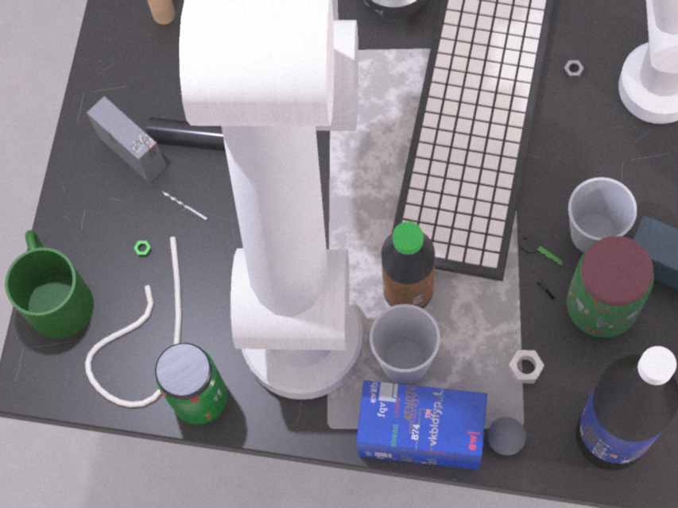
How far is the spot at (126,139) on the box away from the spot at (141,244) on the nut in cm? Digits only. 12.1
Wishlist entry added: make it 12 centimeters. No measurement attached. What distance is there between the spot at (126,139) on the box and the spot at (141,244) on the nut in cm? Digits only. 12.1
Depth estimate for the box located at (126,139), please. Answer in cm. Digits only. 156.8
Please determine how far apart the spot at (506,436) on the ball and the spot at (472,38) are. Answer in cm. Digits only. 47.4
